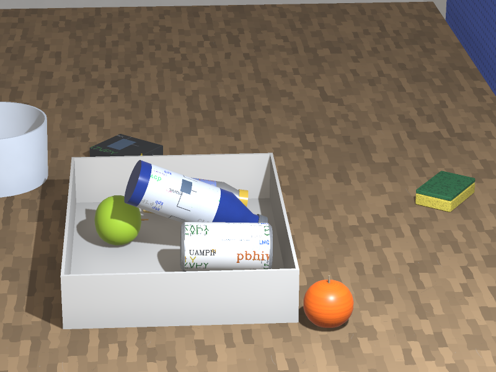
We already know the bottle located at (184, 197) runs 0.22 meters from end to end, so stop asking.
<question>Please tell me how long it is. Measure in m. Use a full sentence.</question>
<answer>Along its longest axis, the bottle located at (184, 197) measures 0.22 meters.</answer>
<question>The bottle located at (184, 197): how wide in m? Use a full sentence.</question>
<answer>In reality, the bottle located at (184, 197) is 0.07 meters wide.</answer>
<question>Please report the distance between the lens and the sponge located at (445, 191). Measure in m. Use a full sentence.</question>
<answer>The z-distance from the camera to the sponge located at (445, 191) is 2.89 meters.</answer>
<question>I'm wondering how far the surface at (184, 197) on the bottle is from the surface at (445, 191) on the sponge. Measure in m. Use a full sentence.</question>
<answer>Measured point to point, the surface at (445, 191) on the sponge and the surface at (184, 197) on the bottle are 0.55 meters apart.</answer>
